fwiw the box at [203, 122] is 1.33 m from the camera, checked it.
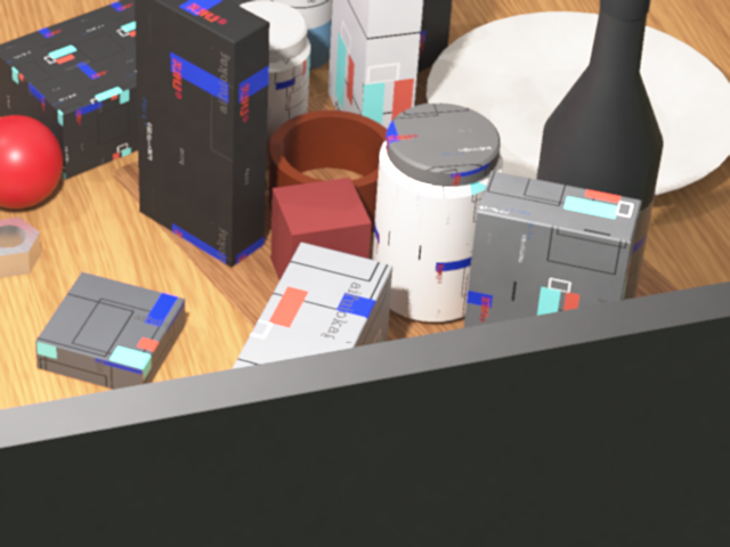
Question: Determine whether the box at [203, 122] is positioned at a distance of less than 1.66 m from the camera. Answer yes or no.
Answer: Yes.

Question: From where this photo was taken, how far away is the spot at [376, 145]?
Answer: About 1.44 m.

